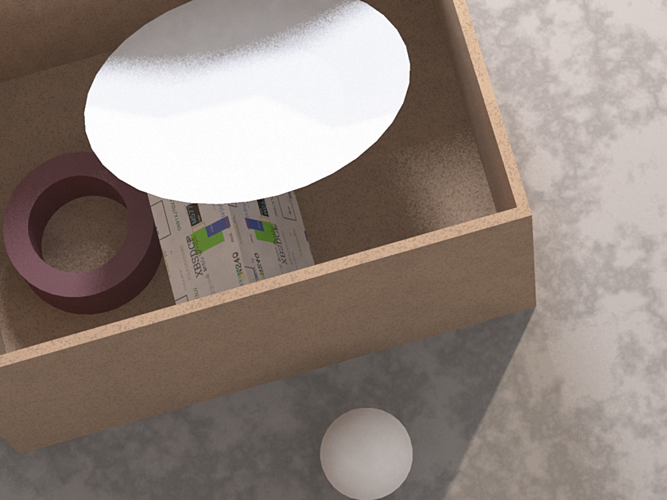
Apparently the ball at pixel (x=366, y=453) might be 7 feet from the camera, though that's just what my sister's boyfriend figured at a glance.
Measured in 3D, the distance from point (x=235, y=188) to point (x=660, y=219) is 1.2 feet.
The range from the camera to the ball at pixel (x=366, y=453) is 5.5 feet.
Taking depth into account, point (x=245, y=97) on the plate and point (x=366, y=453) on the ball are 0.9 feet apart.
